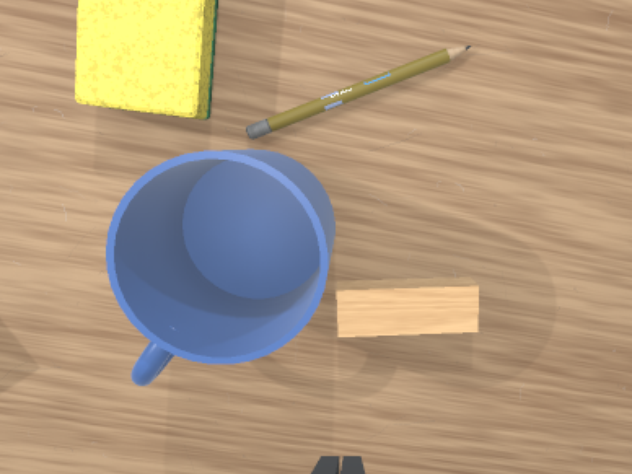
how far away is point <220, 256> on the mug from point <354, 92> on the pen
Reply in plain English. A string stretched from point <354, 92> on the pen to point <220, 256> on the mug would measure 114mm.
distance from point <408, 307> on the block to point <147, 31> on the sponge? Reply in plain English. Going straight from point <408, 307> on the block to point <147, 31> on the sponge covers 184mm.
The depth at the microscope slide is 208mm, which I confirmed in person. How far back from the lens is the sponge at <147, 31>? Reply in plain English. The sponge at <147, 31> sits 277mm from the camera.
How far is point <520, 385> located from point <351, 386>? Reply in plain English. As the crow flies, point <520, 385> to point <351, 386> is 100mm.
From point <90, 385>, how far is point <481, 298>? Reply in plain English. In the real scene, point <90, 385> and point <481, 298> are separated by 226mm, point to point.
